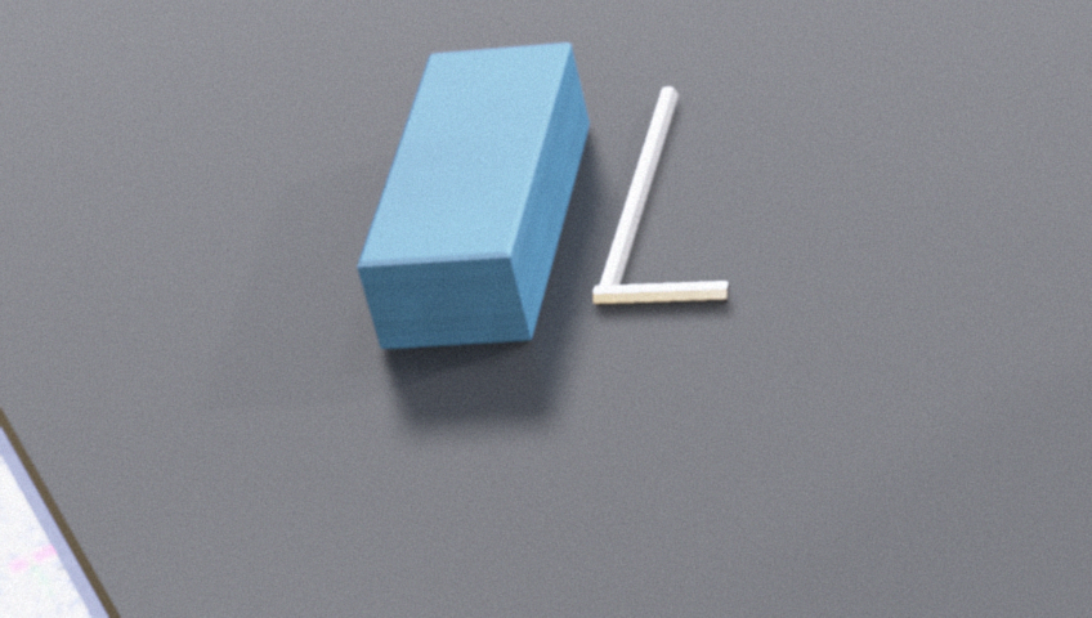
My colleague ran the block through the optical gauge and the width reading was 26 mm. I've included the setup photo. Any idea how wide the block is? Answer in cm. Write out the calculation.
Real size: about 2.6 cm (as stated)
No estimate is needed, so the answer is 2.6 cm.
